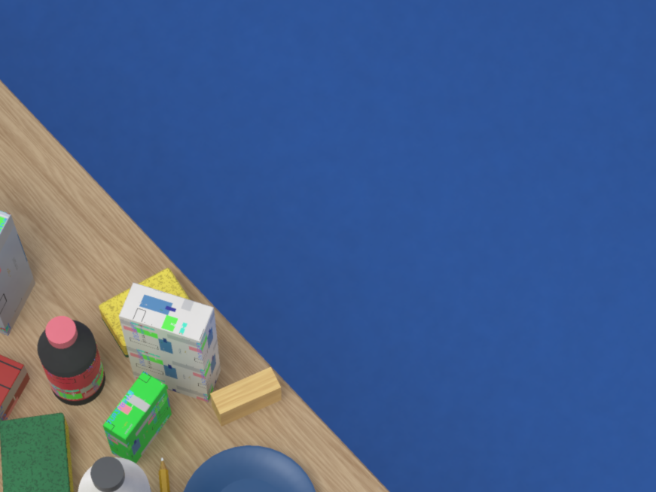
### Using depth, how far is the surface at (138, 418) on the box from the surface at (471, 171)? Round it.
129cm.

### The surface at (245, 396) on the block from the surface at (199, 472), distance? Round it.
9cm.

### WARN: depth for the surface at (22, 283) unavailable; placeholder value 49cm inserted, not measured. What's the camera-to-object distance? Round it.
158cm.

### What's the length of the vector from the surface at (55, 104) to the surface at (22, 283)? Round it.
115cm.

